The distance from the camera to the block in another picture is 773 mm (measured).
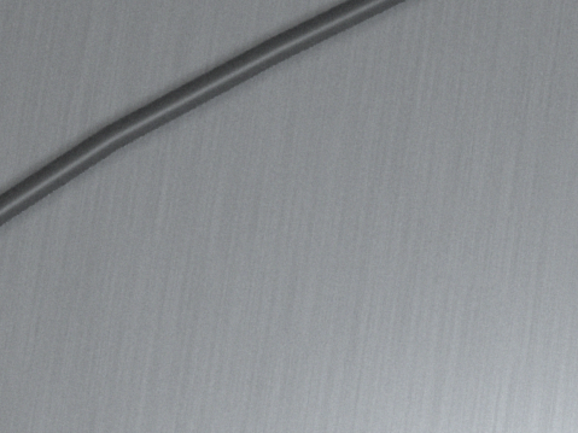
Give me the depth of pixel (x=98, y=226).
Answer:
435 mm.
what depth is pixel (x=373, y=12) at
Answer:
440 mm.
